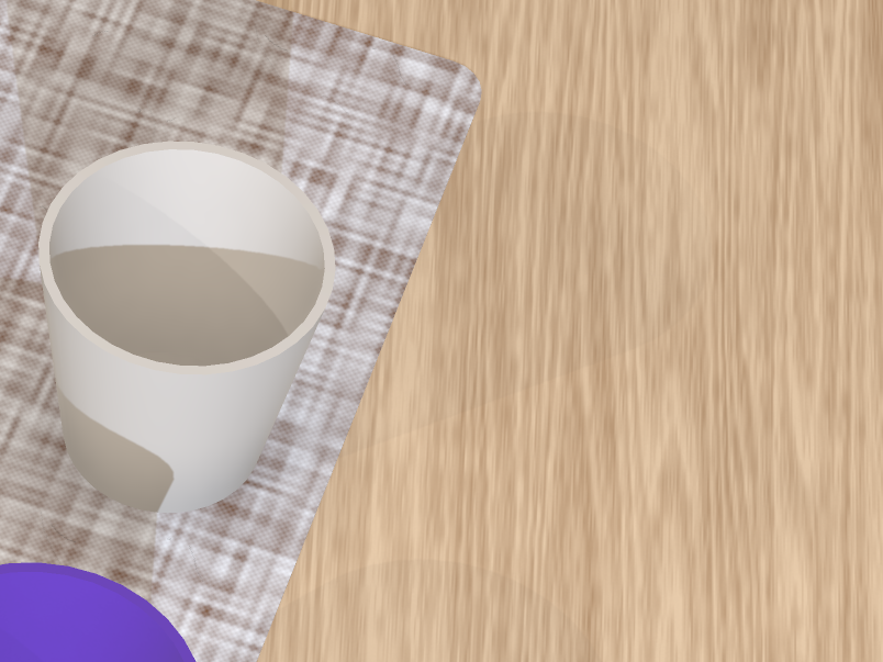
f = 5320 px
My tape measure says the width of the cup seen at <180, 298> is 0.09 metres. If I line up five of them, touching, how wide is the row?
0.45 metres
